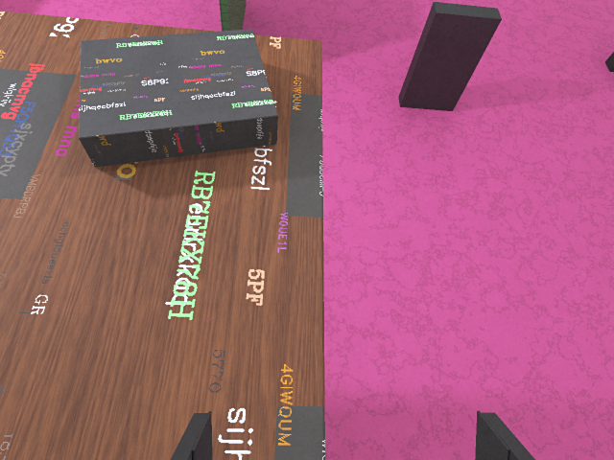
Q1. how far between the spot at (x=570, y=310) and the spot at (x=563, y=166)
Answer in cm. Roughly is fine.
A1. Roughly 70 cm in a straight line.

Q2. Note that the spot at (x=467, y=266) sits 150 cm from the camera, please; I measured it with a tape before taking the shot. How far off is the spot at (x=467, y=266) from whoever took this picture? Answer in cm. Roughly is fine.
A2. The depth is 150 cm.

